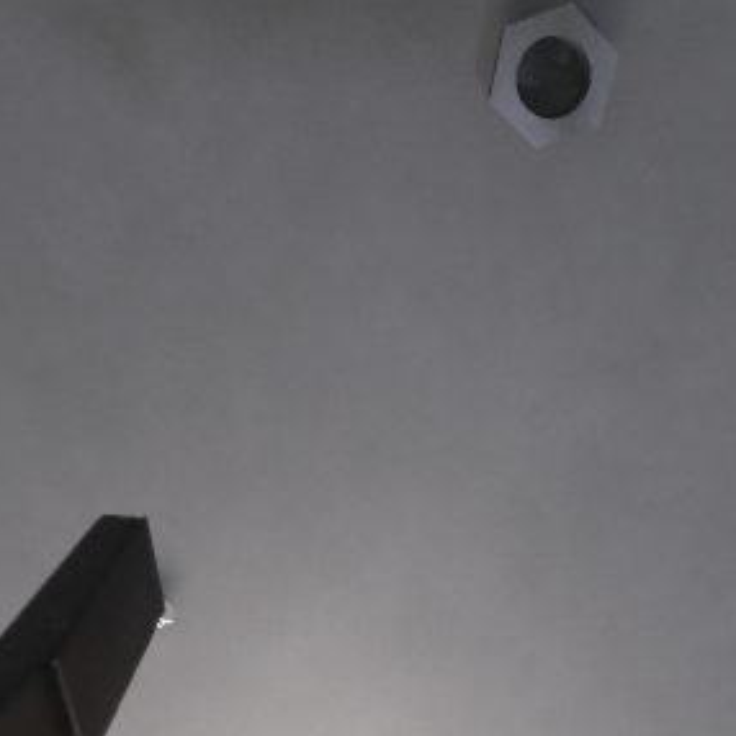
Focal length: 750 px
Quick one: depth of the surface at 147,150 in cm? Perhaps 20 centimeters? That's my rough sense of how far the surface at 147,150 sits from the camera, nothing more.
approx. 25.2 centimeters
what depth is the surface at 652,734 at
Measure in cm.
approx. 32.4 centimeters
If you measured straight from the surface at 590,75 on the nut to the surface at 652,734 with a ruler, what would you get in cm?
approx. 28.7 centimeters
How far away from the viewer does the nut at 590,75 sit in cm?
approx. 21.2 centimeters
